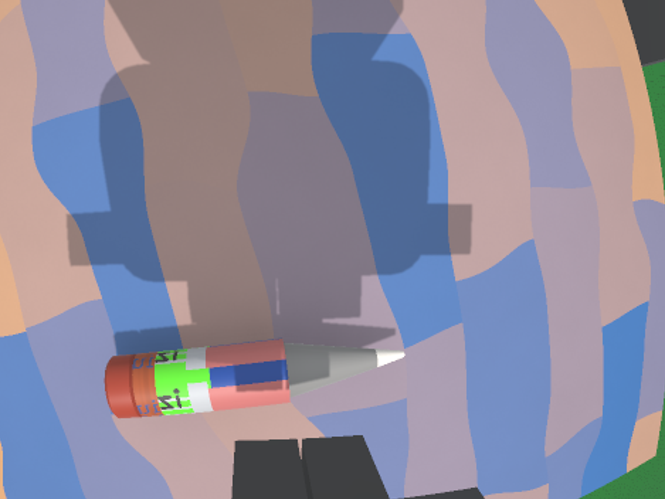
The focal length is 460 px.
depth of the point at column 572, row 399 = 16 cm
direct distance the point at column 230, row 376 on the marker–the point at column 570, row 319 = 12.2 cm
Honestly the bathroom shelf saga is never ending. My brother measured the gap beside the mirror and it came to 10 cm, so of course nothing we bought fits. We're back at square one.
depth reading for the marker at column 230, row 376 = 11.7 cm
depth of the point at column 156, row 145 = 12.4 cm
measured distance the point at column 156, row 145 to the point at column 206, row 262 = 3.7 cm
